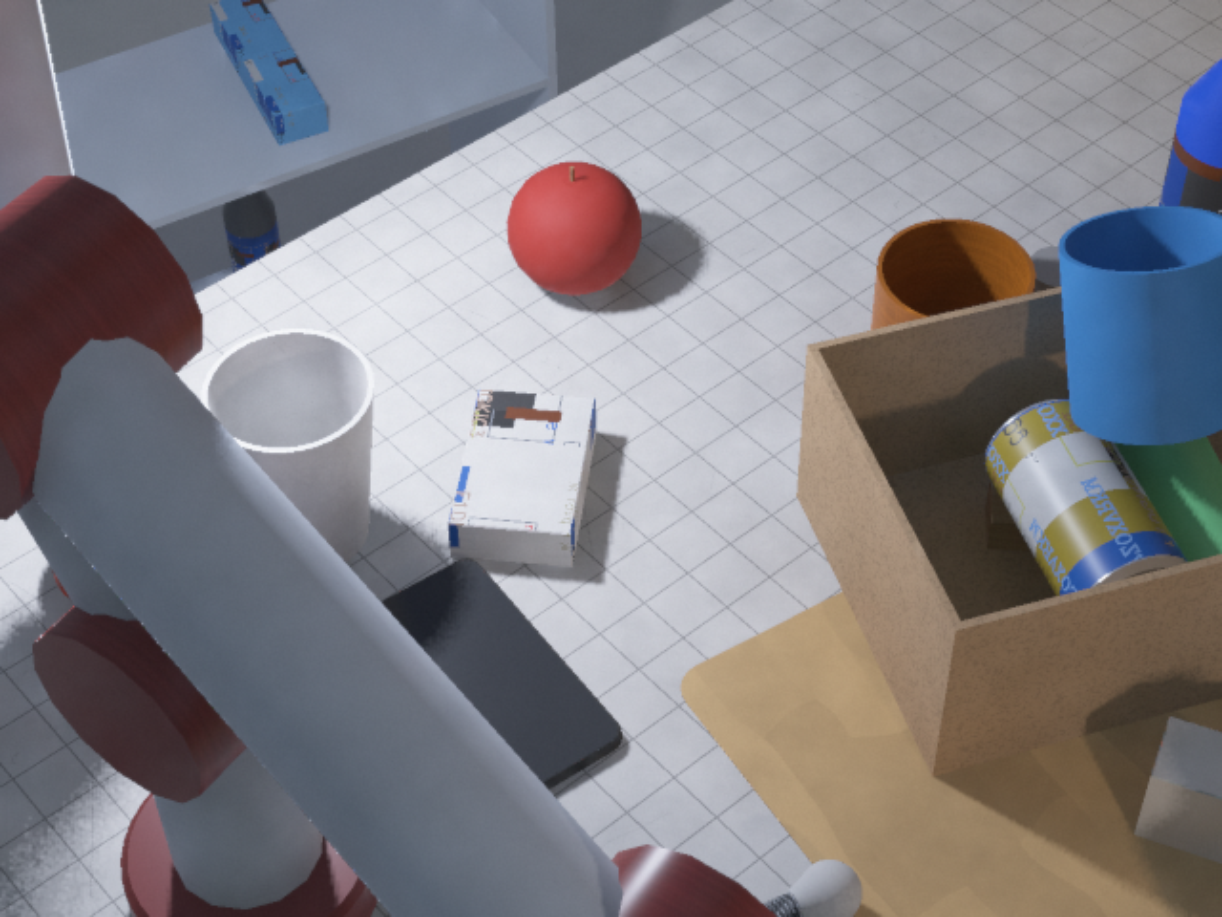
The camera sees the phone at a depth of 117.5 cm.
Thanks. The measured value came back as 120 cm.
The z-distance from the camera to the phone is 120 cm.
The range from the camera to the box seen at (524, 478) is 126.6 cm.
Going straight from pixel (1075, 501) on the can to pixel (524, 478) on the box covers 30.9 cm.
